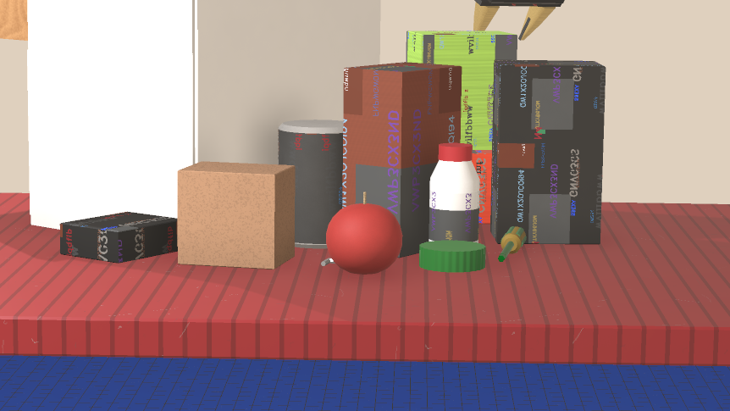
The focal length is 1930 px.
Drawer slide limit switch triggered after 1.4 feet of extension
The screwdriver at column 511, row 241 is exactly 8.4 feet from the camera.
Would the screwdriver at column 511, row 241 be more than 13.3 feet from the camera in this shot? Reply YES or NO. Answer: NO.
